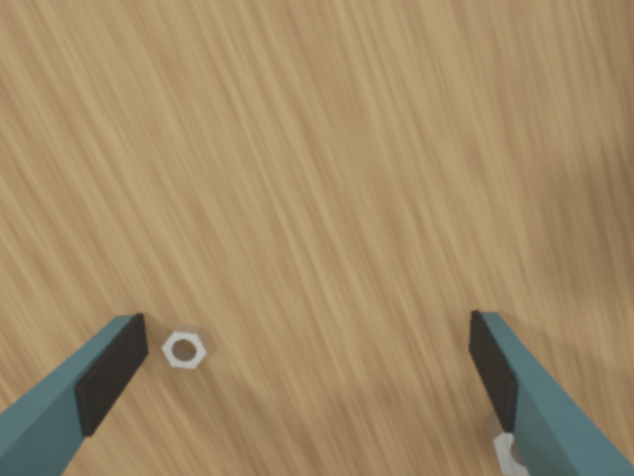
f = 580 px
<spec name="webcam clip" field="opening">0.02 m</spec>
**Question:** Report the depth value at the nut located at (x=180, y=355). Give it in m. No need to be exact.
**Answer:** Close to 0.15 m.

